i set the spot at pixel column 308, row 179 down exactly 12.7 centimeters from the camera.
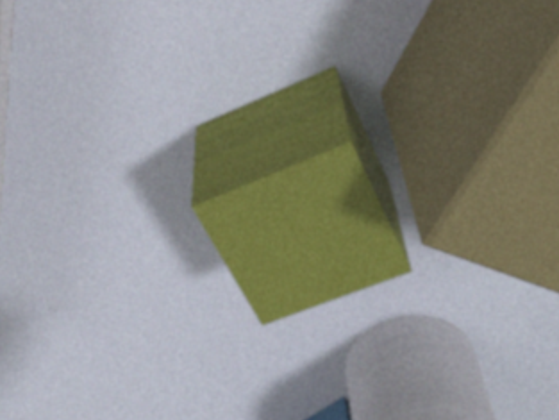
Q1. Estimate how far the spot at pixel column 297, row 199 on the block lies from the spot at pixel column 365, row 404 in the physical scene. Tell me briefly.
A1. 4.4 centimeters

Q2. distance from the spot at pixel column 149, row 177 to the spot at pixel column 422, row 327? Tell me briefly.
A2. Straight line: 5 centimeters.

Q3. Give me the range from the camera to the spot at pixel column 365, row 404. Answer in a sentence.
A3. The depth is 15.7 centimeters.

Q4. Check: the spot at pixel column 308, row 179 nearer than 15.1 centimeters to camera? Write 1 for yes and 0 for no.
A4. 1

